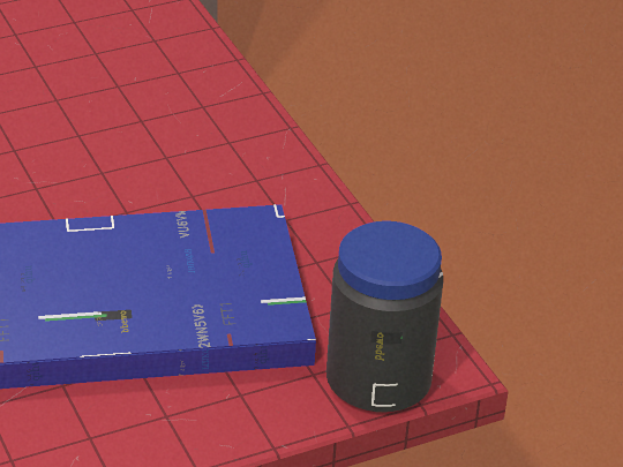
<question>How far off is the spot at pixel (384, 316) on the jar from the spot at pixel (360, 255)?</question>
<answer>Roughly 41 mm.</answer>
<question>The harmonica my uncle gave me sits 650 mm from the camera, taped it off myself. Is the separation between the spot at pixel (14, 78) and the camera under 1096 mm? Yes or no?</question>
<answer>No.</answer>
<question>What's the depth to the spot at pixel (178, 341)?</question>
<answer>Roughly 1219 mm.</answer>
